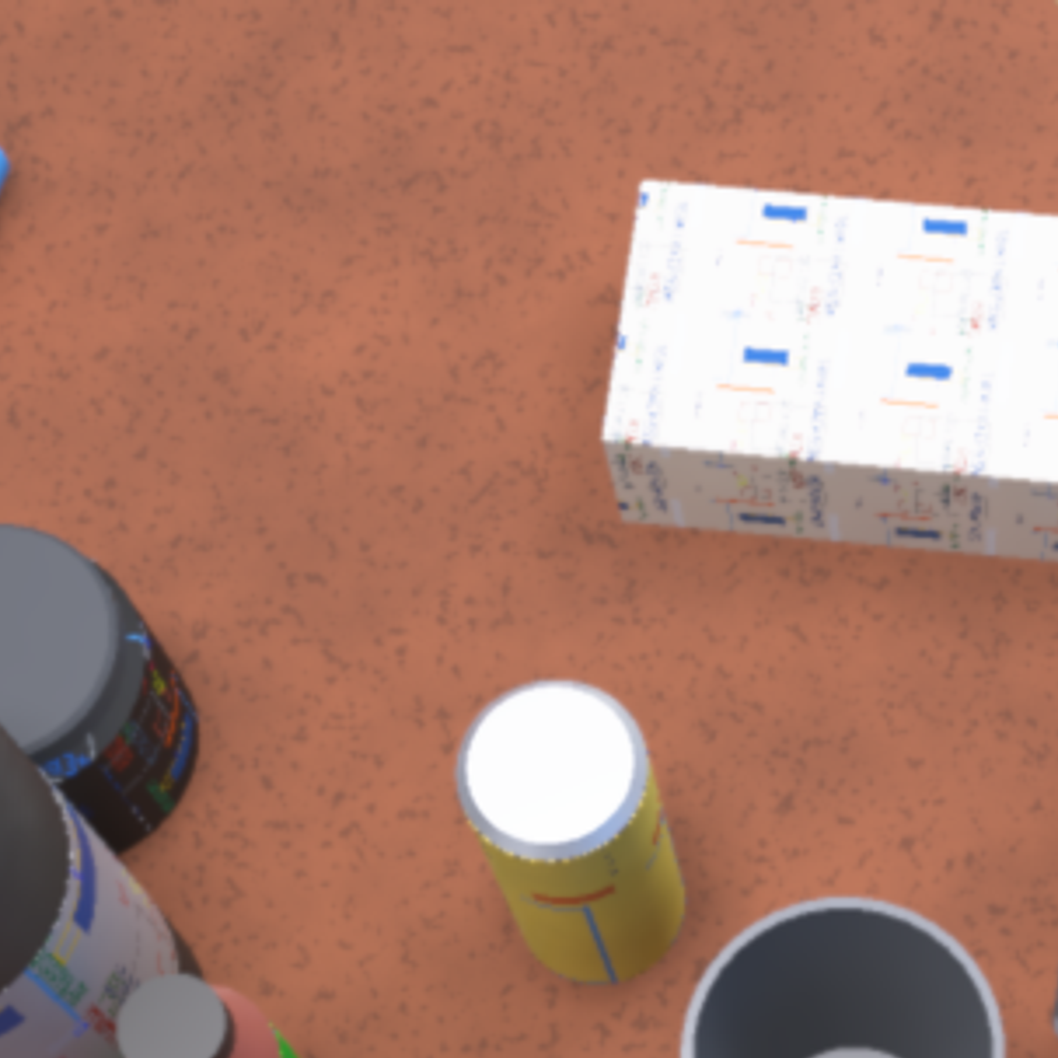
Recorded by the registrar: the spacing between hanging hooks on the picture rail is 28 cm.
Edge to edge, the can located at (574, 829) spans 4.8 cm.
